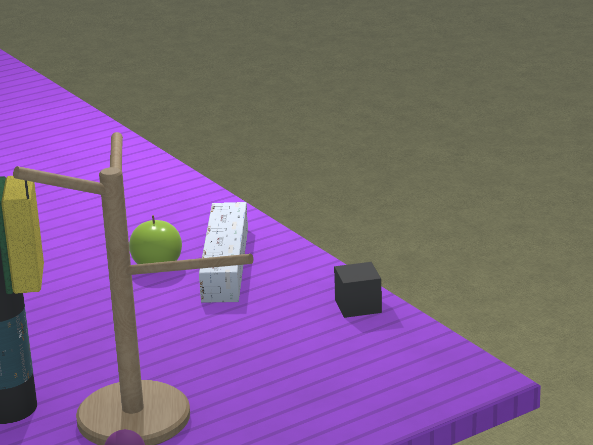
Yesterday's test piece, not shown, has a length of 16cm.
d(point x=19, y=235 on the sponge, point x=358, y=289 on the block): 45cm
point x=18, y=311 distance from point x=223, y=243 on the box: 36cm
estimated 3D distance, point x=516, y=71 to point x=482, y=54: 21cm
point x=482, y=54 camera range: 526cm
